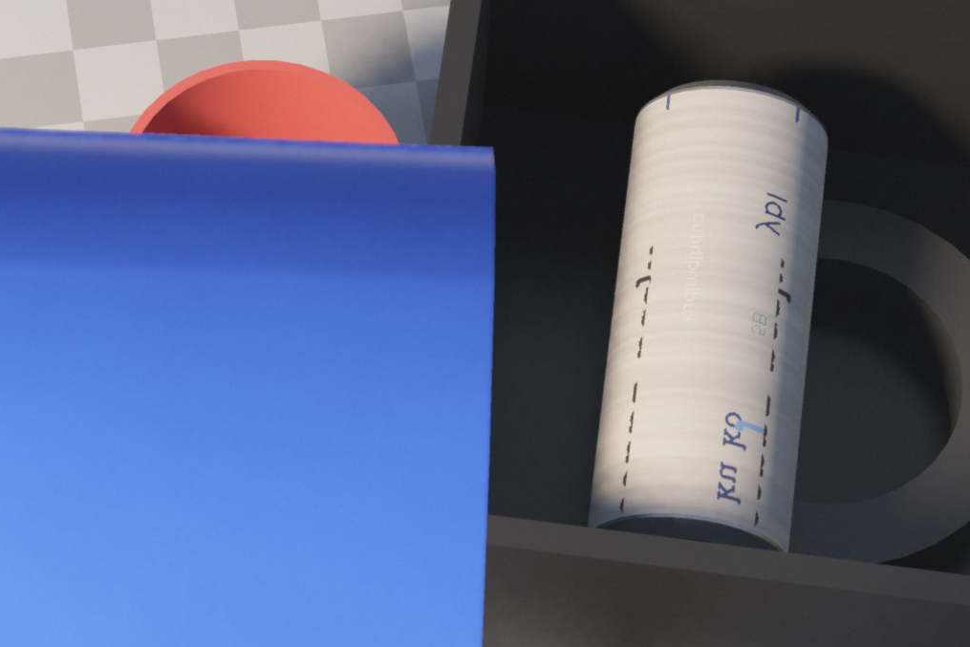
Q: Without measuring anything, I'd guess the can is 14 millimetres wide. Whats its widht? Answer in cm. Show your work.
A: Depth ≈ 112.2 cm
Edges: (615, 299), (809, 322)
Apparent size = √((809 − 615)² + (322 − 299)²) = 195 px
Focal length ≈ 4210 px
Actual size = depth × apparent size / focal length = 112.2 × 195 / 4210 = 5.2 cm
